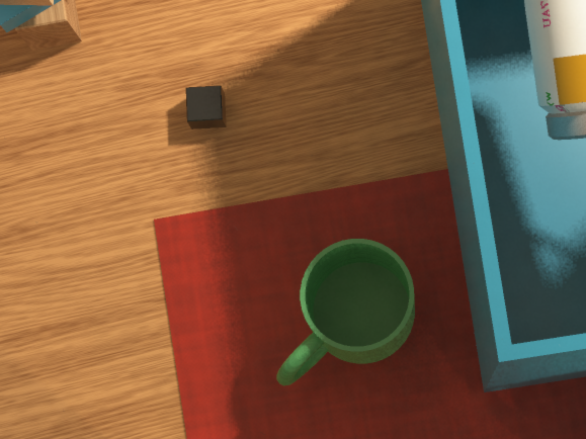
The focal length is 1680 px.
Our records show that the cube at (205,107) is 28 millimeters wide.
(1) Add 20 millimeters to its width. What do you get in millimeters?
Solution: 48 millimeters
